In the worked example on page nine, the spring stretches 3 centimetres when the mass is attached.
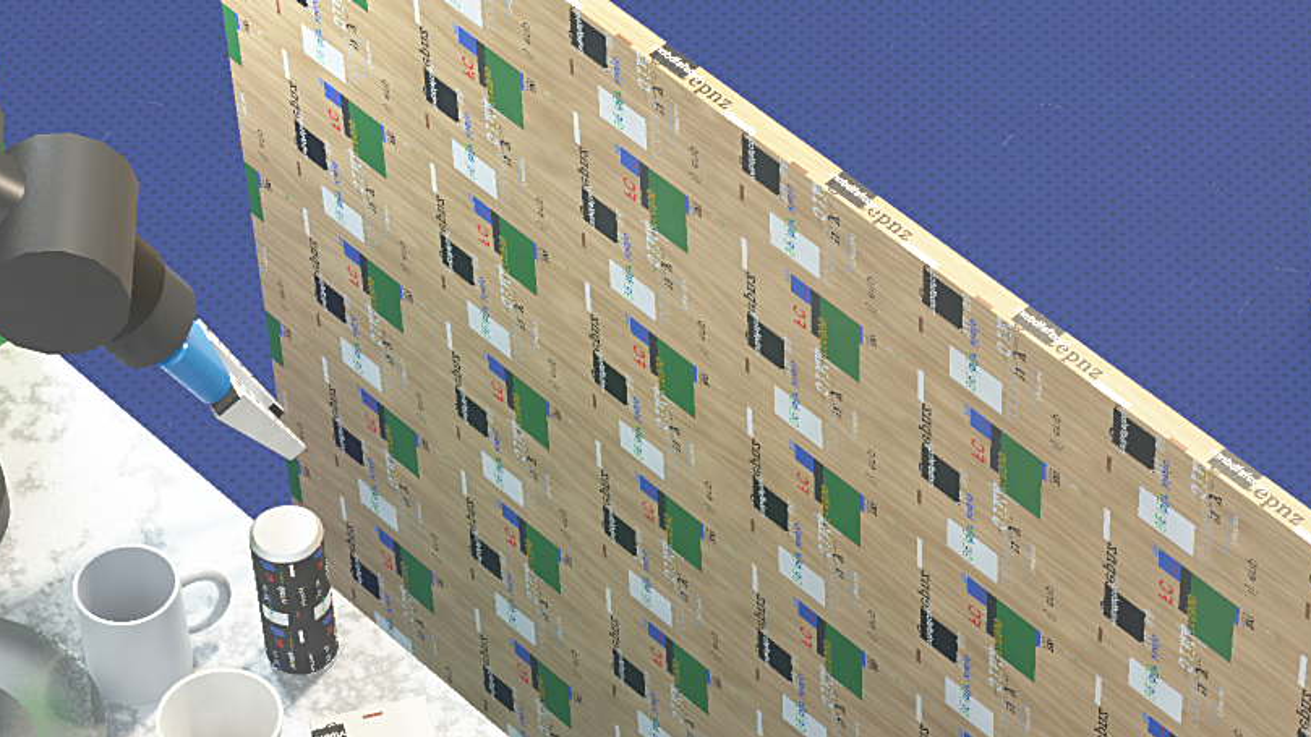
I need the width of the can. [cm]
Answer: Approximately 5 centimetres.
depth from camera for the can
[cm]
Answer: Approximately 350 centimetres.
